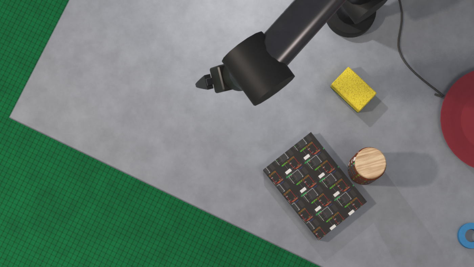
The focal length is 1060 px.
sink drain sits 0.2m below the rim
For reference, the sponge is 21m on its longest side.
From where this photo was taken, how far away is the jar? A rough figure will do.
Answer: 2.5m
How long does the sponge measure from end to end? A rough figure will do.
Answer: About 0.1m, going by the photo. Is 21m a typo?
